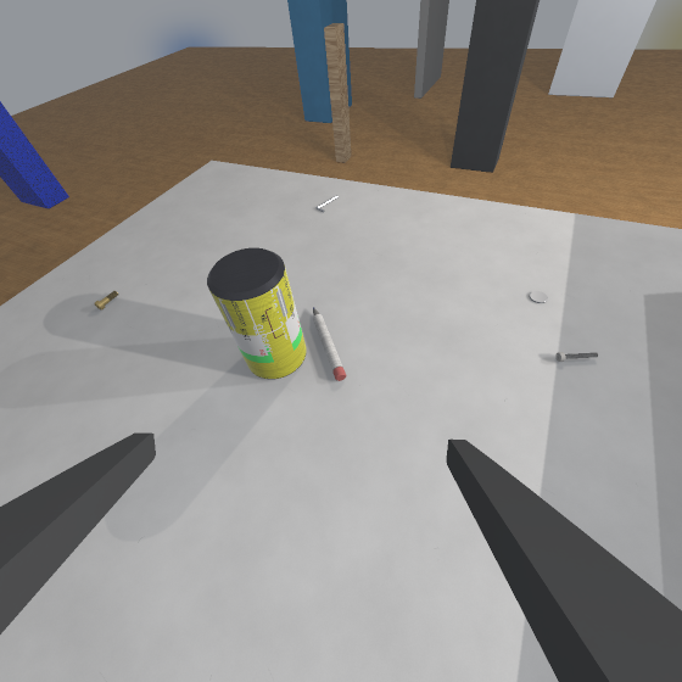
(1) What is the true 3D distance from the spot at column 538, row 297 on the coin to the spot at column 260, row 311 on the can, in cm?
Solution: 32
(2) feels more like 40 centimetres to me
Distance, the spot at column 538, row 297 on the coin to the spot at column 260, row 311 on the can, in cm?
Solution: 32
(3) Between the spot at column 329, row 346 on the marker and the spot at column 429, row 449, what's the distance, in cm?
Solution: 14.4
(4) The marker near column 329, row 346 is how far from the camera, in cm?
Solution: 37.1
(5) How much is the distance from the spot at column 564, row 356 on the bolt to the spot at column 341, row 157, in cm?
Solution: 211.6
